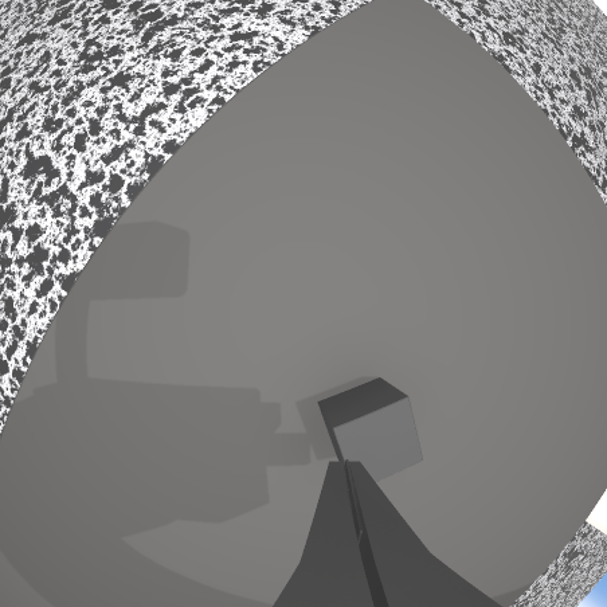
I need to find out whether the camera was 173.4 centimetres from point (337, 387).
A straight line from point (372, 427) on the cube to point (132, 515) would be 14.8 centimetres long.
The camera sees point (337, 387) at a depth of 15.6 centimetres.
